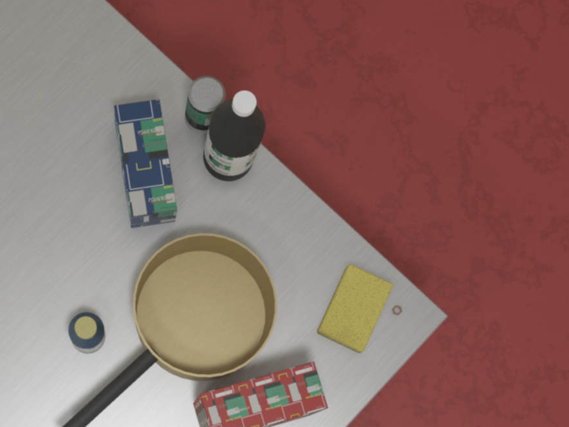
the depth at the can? About 195 cm
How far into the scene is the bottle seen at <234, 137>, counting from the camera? About 186 cm
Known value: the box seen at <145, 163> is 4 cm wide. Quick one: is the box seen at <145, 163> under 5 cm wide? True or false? True
